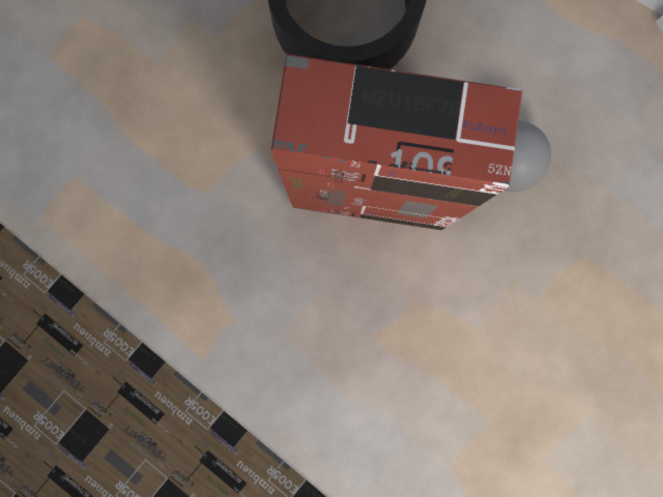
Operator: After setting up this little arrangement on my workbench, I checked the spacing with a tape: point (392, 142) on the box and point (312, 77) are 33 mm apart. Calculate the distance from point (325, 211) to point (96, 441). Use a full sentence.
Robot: Between point (325, 211) and point (96, 441), the distance is 767 mm.
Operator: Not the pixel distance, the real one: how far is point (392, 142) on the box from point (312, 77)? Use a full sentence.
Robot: Measured in 3D, the distance from point (392, 142) on the box to point (312, 77) is 33 mm.
